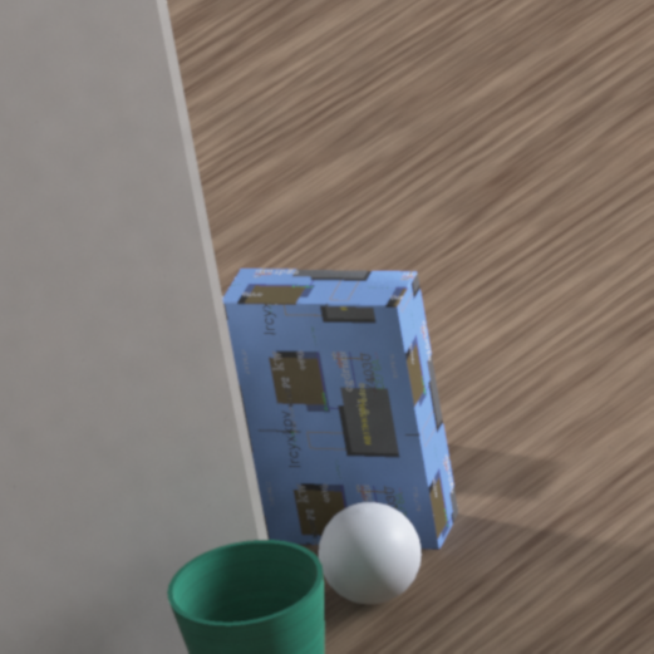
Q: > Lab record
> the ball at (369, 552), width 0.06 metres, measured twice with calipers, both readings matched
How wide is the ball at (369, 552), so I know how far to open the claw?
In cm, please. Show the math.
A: True size = 6.0 cm (your figure)
No estimate is needed, so the answer is 6.0 cm.
